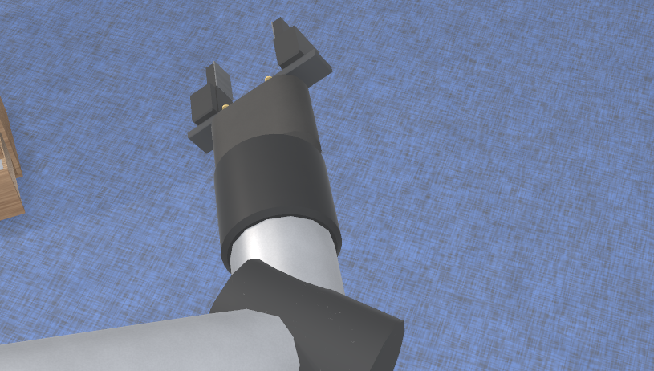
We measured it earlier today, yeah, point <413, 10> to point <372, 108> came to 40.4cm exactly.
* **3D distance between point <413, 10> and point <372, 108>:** 40.4cm
